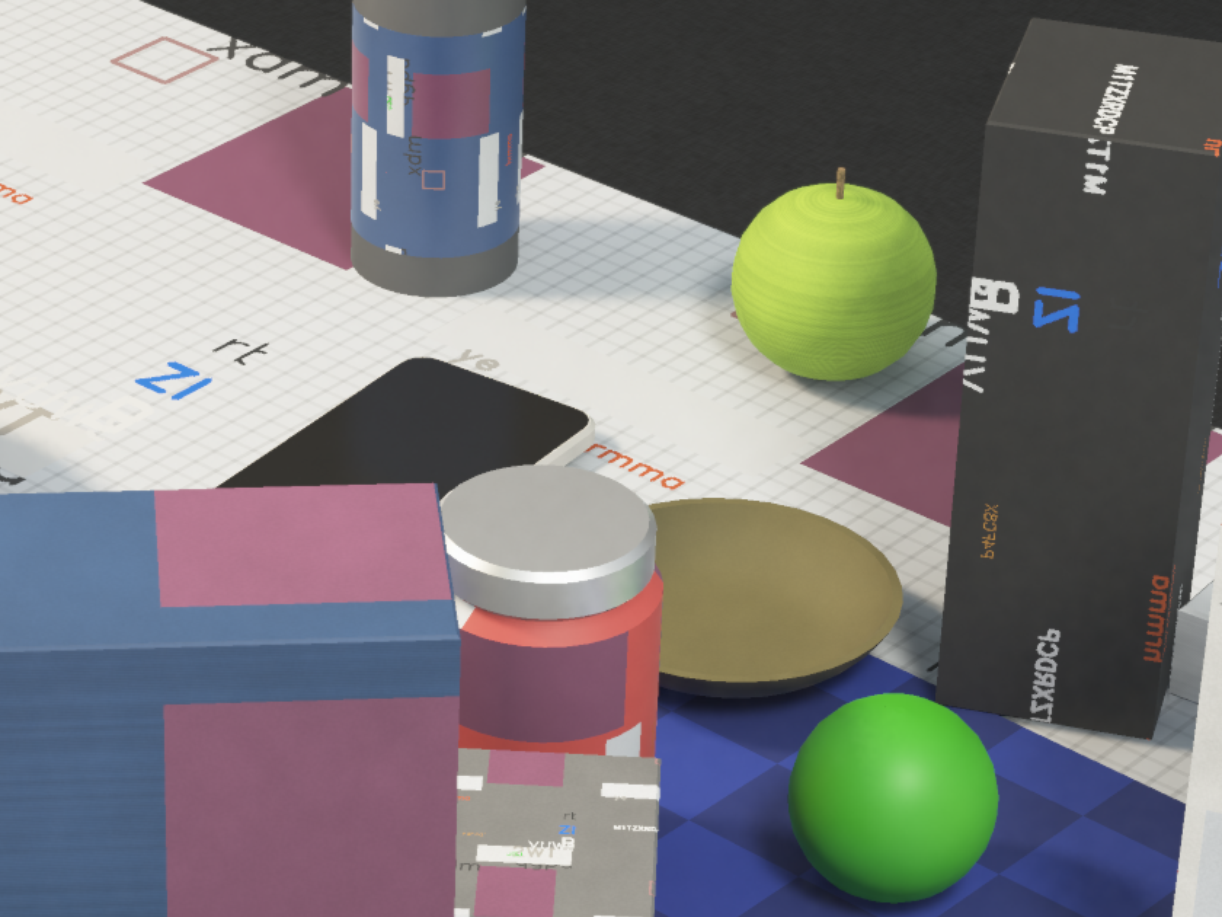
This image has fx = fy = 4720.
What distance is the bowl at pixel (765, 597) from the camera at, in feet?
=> ~4.6 ft.
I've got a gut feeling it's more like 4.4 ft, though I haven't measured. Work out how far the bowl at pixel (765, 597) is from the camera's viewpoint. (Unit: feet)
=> ~4.6 ft.
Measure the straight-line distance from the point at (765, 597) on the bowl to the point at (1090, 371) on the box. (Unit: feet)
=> ~0.5 ft.
